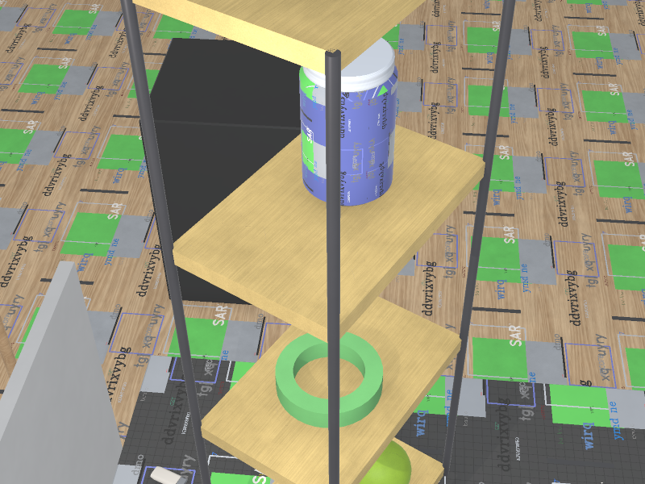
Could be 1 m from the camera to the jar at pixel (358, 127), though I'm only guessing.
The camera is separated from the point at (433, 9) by 3.825 m.
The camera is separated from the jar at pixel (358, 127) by 0.793 m.
